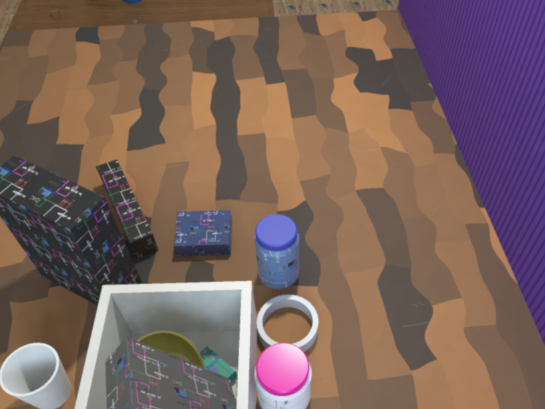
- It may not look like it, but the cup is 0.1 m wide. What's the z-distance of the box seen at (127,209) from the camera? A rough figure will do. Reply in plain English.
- Seen from the camera, the box seen at (127,209) lies at a depth of 0.97 m.
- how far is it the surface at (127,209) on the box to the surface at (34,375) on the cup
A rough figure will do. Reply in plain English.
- Going straight from the surface at (127,209) on the box to the surface at (34,375) on the cup covers 0.32 m.
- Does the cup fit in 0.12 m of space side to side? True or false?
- true
